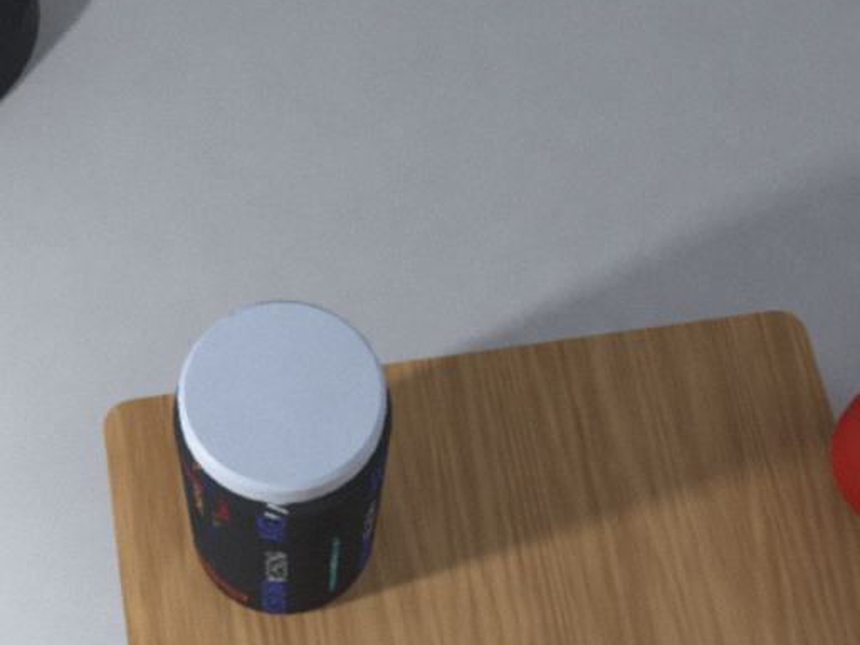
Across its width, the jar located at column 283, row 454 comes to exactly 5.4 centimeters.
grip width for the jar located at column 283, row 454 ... 5.4 centimeters
